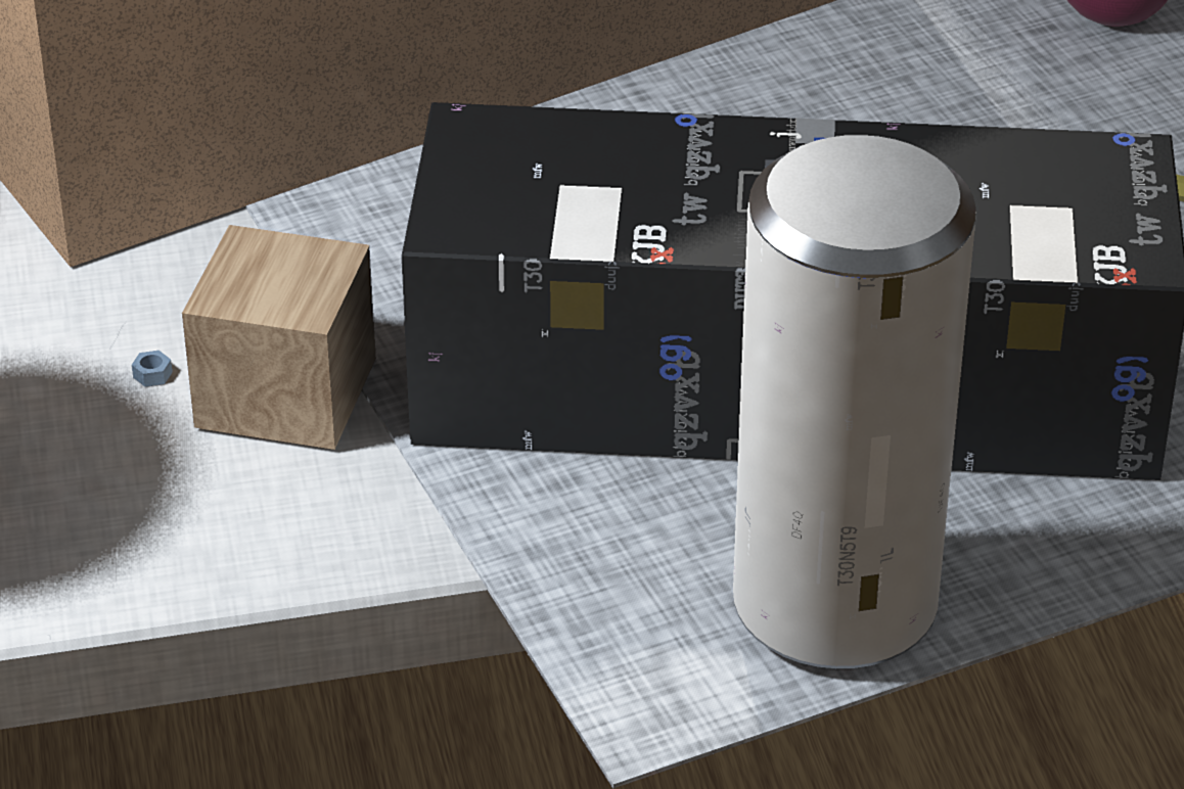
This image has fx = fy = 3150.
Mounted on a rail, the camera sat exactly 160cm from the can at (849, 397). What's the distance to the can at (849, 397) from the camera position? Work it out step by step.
Distance ≈ 160.0 cm, as given
There's nothing to calculate: the depth is 160.0 cm.
